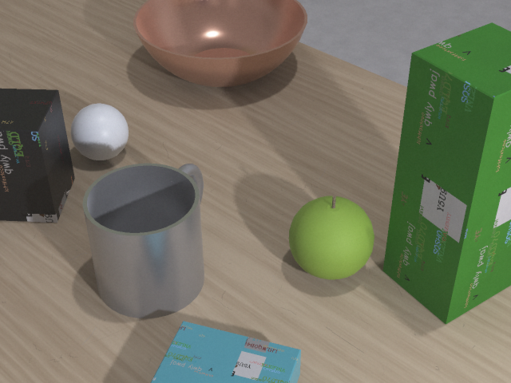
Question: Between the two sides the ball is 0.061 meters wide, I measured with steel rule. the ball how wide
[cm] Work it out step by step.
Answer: Actual size ≈ 6.1 cm (as stated)
No estimate is needed, so the answer is 6.1 cm.
